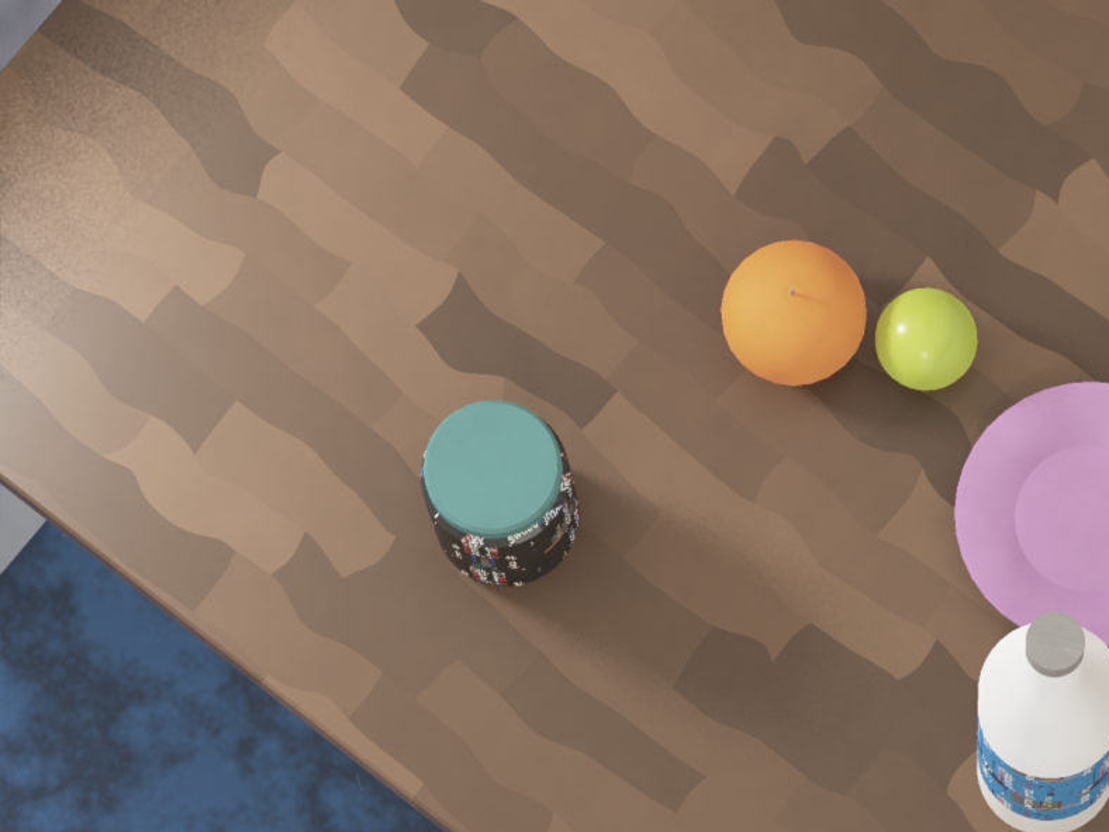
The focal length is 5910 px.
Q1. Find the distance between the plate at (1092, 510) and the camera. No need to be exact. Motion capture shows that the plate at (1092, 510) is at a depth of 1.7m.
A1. 1.7m

